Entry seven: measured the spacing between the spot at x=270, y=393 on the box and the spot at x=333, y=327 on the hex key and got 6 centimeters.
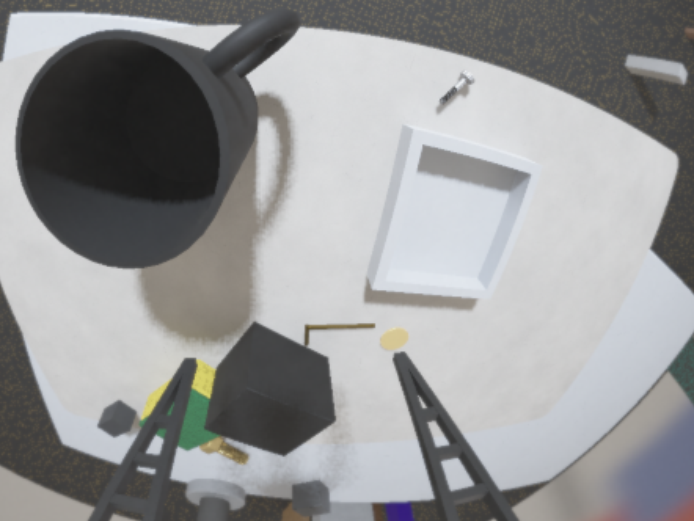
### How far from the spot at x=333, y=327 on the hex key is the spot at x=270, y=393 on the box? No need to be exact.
6 centimeters

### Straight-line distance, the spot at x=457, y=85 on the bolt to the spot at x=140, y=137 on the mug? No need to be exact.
15 centimeters

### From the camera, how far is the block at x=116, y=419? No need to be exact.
21 centimeters

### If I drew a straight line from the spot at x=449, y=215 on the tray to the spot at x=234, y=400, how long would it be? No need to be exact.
15 centimeters

